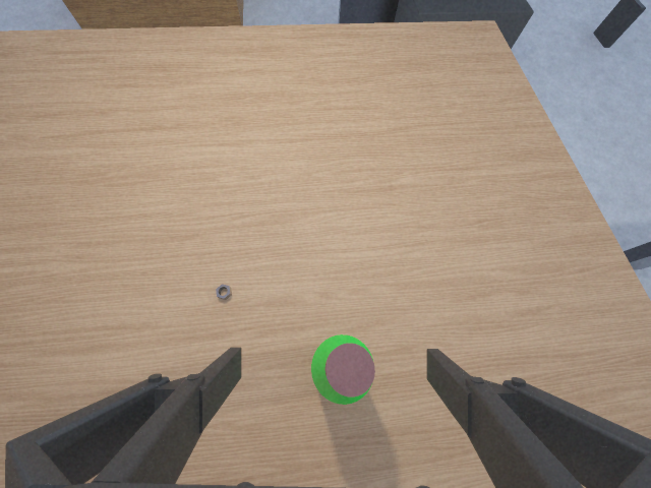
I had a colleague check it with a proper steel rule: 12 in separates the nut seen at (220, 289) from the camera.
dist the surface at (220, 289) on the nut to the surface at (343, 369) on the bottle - 8 in.
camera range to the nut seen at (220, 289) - 12 in.
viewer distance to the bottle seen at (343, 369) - 6 in.
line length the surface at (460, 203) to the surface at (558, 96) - 59 in.
